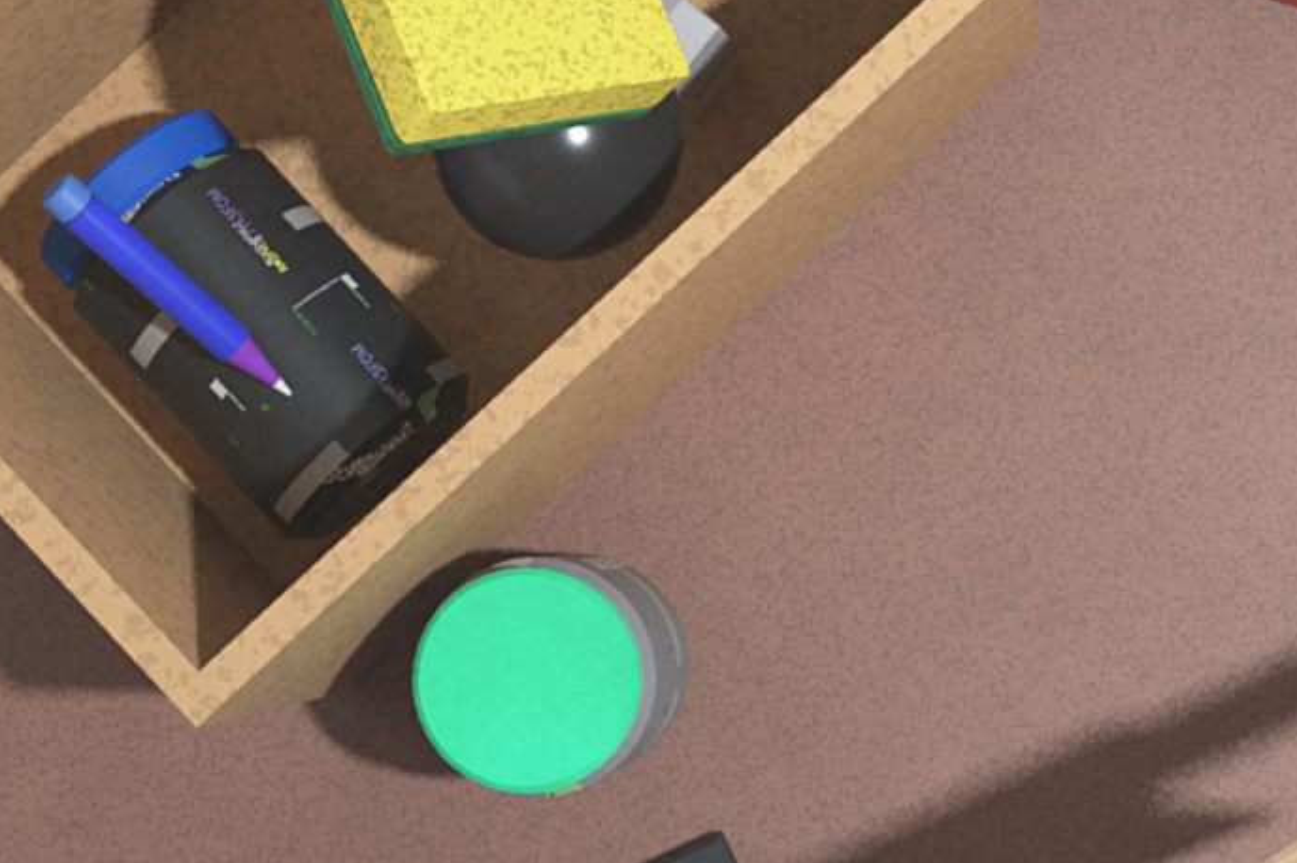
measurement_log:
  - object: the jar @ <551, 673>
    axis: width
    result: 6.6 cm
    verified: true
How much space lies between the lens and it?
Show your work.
Physical size = 6.6 cm, as given
Edge pixels: (497, 565), (603, 777)
Size in pixels = sqrt((603 - 497)^2 + (777 - 565)^2) = 237 px
Focal length ≈ 3520 px
Distance = focal length * physical size / size in pixels = 3520 * 6.6 / 237 = 98.0 cm
